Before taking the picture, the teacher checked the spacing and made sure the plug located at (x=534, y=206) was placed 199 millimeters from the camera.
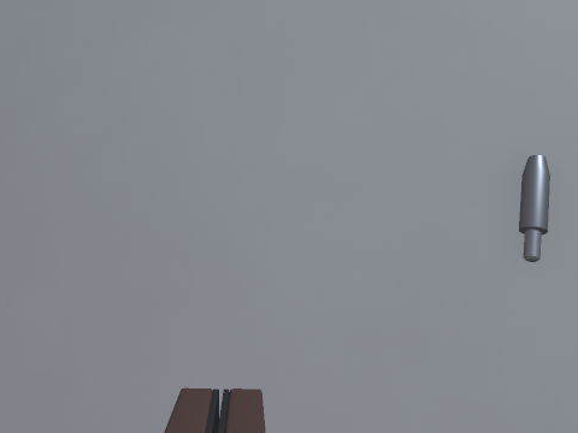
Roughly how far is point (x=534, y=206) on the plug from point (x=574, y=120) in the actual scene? 45 millimeters
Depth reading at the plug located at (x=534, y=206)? 199 millimeters
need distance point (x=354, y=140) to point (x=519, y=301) 87 millimeters
